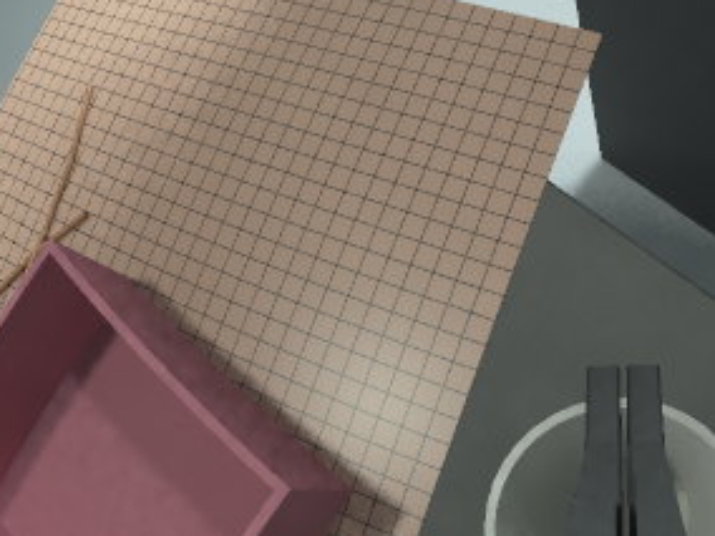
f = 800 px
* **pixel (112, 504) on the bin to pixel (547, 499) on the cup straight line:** 23.5cm
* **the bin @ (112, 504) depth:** 39.9cm
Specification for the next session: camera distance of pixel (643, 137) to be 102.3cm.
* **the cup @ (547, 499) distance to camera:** 28.2cm
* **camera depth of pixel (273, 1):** 45.4cm
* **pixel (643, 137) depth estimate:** 93.7cm
